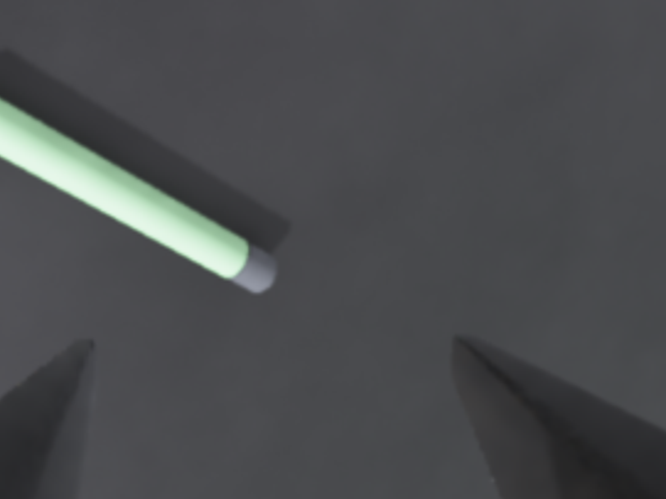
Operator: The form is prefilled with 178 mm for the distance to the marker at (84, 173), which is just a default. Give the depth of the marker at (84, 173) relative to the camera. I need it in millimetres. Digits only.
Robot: 190
